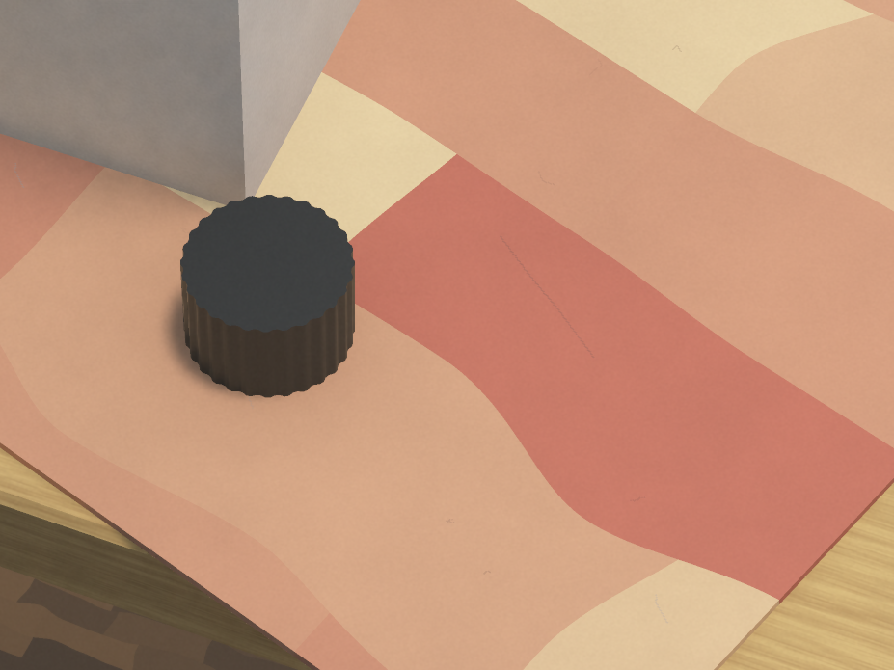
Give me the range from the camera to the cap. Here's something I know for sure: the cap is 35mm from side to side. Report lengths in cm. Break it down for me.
Actual span ~ 3.5 cm, as given
Endpoints: (182, 296), (354, 296)
Apparent span = 354 - 182 = 172 px
Focal length ~ 4310 px
Depth = focal length * actual span / apparent span = 4310 * 3.5 / 172 = 87.7 cm
